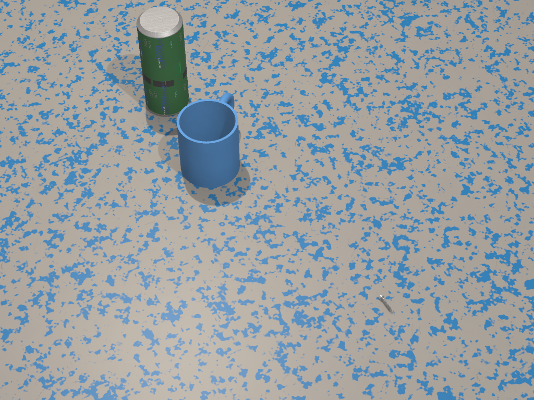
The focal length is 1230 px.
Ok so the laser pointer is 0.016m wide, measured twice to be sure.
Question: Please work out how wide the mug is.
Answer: 0.07m

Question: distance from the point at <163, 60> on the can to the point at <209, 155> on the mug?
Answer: 0.13m

